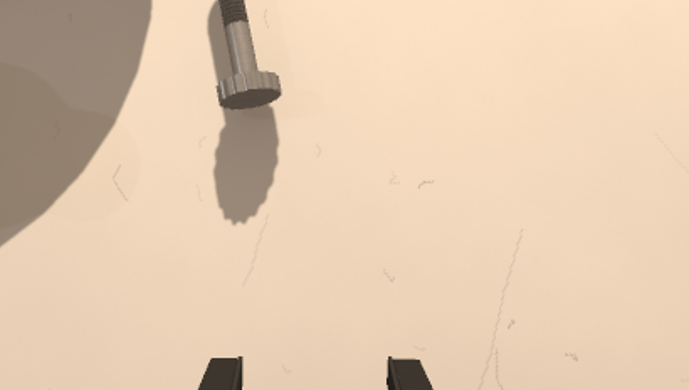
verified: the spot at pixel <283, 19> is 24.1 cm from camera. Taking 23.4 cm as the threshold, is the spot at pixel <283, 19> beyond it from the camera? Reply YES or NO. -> YES.
